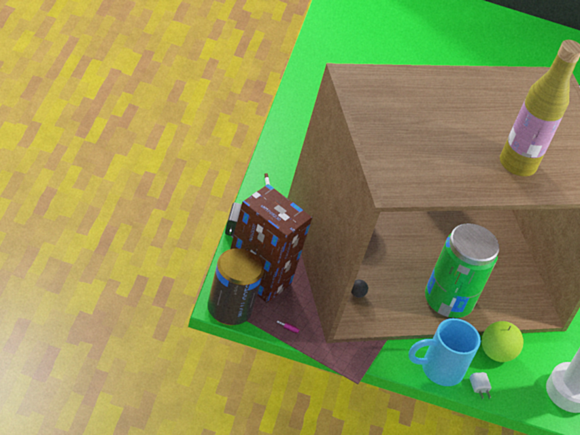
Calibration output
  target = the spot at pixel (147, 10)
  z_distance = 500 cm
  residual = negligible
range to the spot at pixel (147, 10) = 500 cm
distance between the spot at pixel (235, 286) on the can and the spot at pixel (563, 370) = 70 cm
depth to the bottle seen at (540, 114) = 229 cm
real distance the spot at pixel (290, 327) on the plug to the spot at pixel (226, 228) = 28 cm
